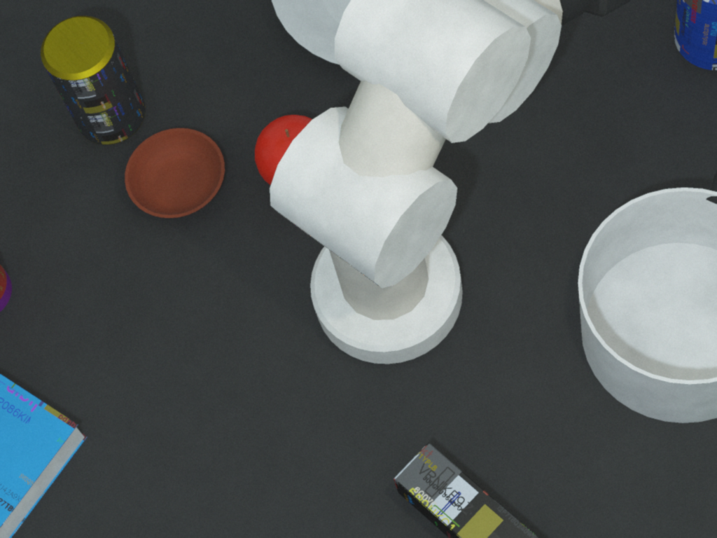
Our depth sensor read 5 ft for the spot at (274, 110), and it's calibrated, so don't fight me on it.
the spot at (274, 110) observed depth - 5 ft
